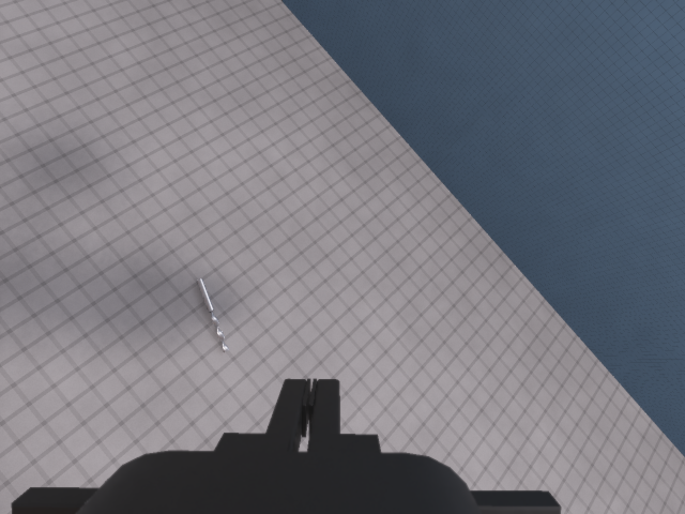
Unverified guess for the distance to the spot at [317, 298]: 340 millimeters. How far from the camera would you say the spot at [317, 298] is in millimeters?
281 millimeters

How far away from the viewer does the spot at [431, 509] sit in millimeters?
61 millimeters

